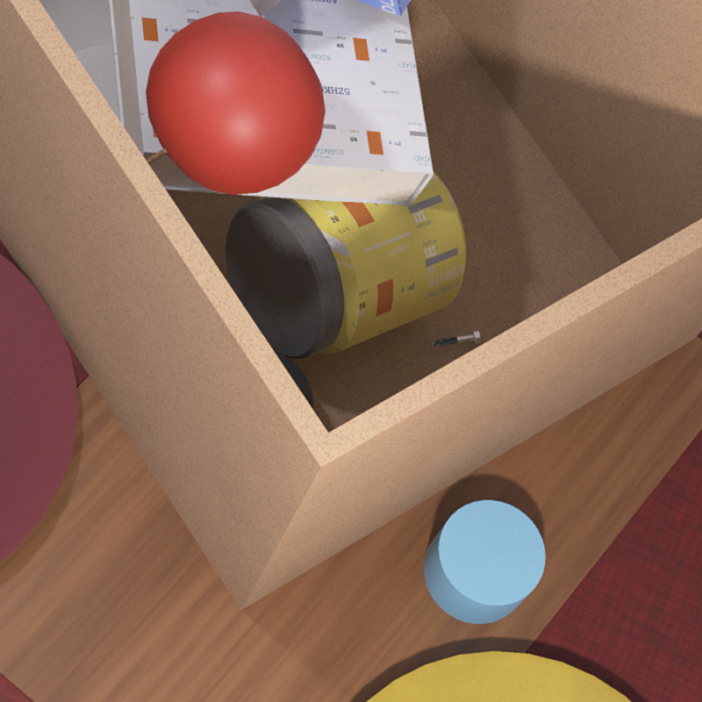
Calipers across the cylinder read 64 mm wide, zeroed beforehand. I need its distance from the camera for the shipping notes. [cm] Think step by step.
Physical size ≈ 6.4 cm, as given
Endpoints: (439, 606), (528, 517)
Apparent size = √((528 − 439)² + (606 − 517)²) = 126 px
Focal length ≈ 2350 px
Depth = focal length × physical size ÷ apparent size = 2350 × 6.4 ÷ 126 = 119.4 cm
